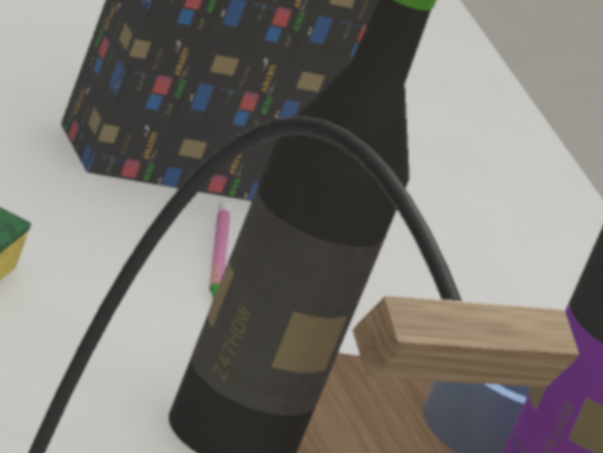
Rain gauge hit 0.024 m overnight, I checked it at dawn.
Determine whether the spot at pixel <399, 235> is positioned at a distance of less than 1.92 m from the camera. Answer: no
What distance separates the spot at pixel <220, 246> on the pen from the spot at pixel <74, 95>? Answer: about 0.16 m
